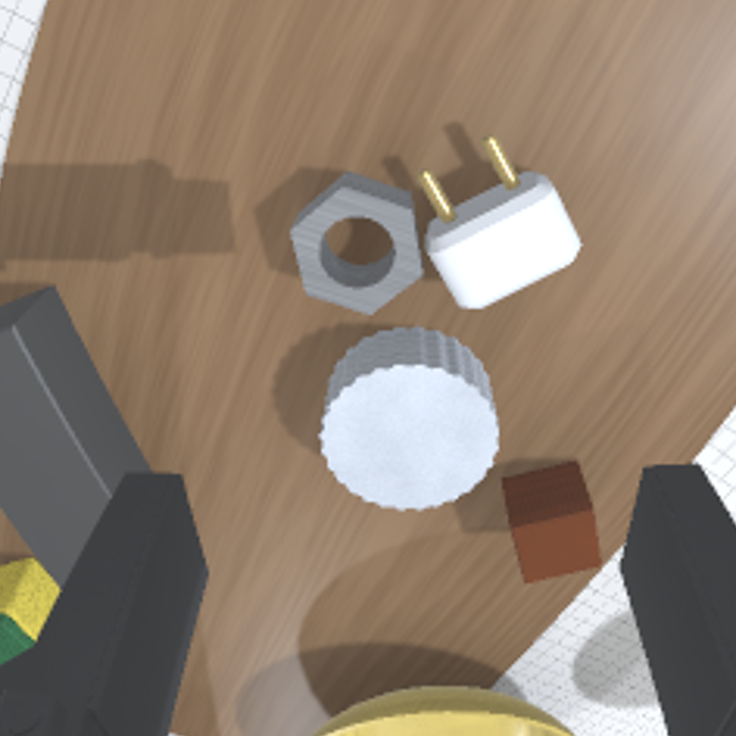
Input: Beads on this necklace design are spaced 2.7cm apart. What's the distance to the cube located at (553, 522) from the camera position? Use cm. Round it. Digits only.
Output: 21
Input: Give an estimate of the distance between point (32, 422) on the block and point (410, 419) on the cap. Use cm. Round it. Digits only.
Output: 12
